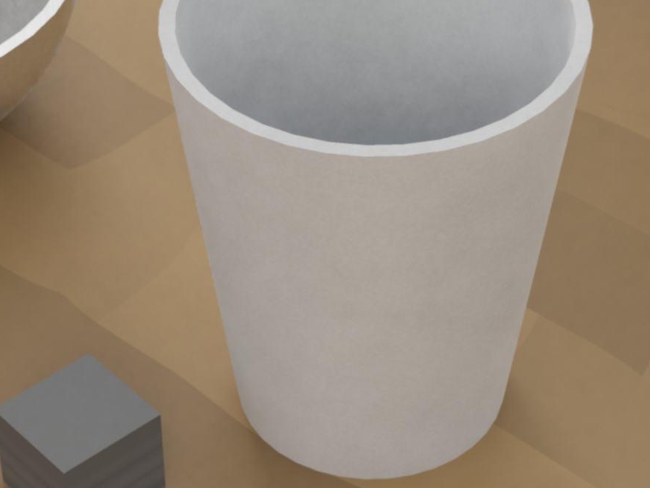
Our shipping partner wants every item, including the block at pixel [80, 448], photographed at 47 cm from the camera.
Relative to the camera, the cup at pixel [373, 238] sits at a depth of 42 cm.
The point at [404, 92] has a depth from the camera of 49 cm.
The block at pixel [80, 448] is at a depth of 46 cm.
